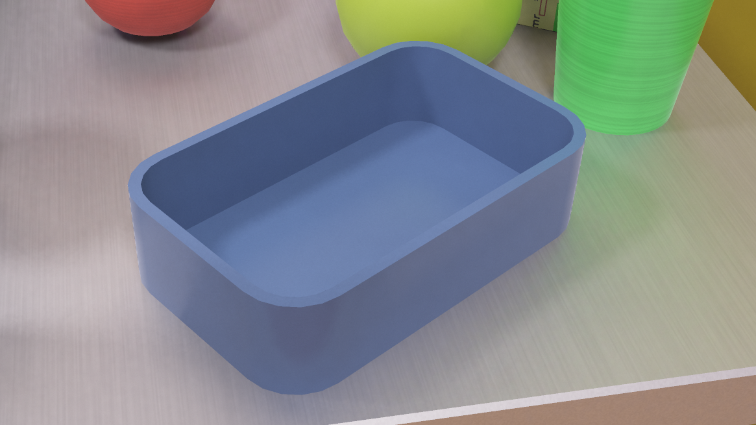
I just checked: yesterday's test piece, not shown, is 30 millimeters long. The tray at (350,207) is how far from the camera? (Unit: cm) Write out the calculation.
Real size ≈ 16.4 cm
Edges: (165, 306), (575, 114)
Size in pixels = √((575 - 165)² + (306 - 114)²) = 453 px
Focal length ≈ 1110 px
Depth = focal length × real size / size in pixels = 1110 × 16.4 / 453 = 40.2 cm
